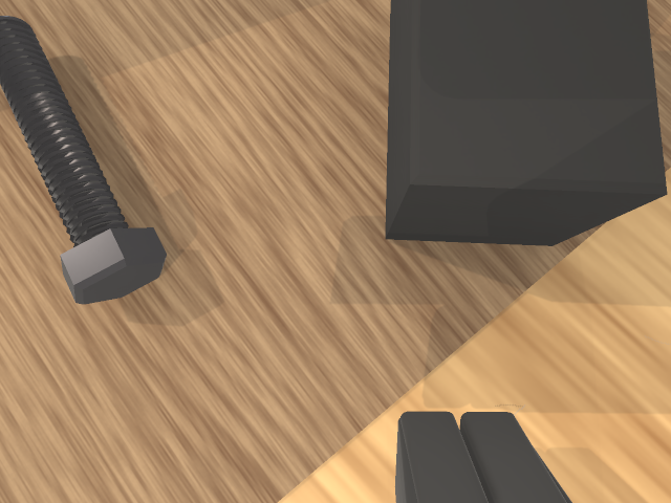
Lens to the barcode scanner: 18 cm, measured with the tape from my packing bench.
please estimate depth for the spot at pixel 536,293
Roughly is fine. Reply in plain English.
Roughly 11 cm from the viewpoint.
